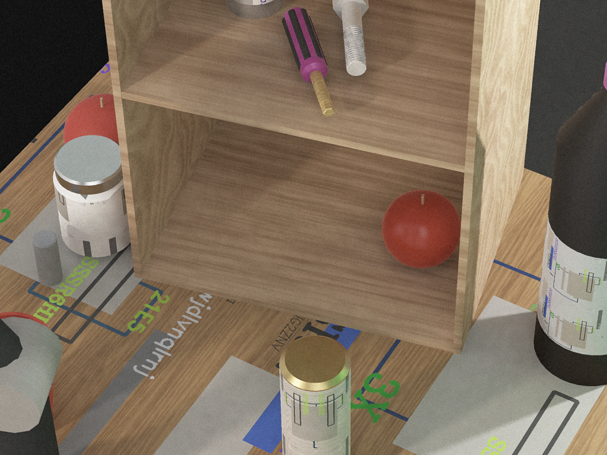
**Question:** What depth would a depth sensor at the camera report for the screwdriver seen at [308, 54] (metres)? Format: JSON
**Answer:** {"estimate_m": 1.5}

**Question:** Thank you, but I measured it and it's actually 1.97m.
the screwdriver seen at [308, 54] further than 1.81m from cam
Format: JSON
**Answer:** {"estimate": true}

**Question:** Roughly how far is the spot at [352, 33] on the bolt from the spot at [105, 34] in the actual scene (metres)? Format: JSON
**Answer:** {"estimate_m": 2.15}

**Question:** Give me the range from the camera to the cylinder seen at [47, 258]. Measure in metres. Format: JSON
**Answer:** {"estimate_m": 2.15}

